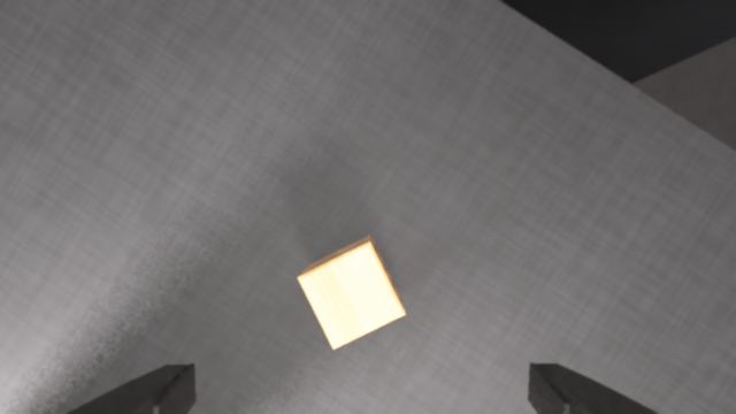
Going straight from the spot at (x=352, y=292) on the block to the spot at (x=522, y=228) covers 4.9 inches.
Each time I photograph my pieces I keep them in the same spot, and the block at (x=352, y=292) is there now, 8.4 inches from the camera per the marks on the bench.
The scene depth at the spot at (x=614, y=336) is 10.1 inches.
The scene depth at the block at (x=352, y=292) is 8.4 inches.
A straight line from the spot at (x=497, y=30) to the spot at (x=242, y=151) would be 7.5 inches long.
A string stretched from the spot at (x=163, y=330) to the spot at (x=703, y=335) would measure 14.3 inches.
